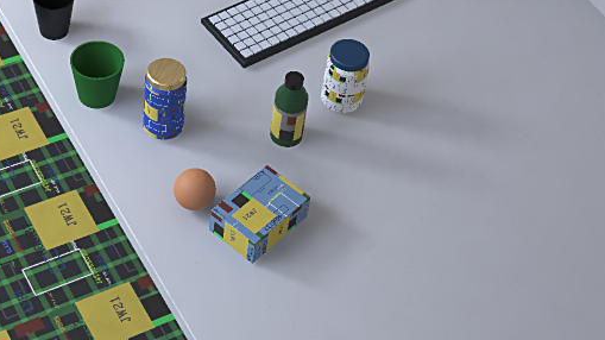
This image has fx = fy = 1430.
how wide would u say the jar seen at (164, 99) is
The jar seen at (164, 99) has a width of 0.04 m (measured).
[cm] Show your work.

Physical size ≈ 4.0 cm (given)
There's nothing to calculate: the width is 4.0 cm.
